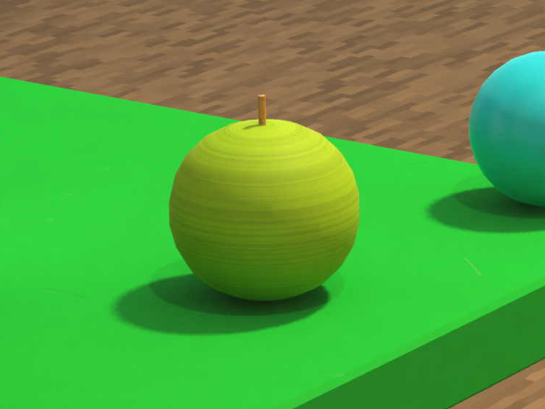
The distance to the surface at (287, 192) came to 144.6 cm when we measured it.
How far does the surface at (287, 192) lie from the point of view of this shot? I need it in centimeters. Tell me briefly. That's 144.6 cm.
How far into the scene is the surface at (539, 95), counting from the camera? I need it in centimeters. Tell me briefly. 157.5 cm from the camera.
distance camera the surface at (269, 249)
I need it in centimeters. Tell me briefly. It's 144.7 cm away.
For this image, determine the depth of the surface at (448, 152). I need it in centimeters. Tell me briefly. 533.4 cm.
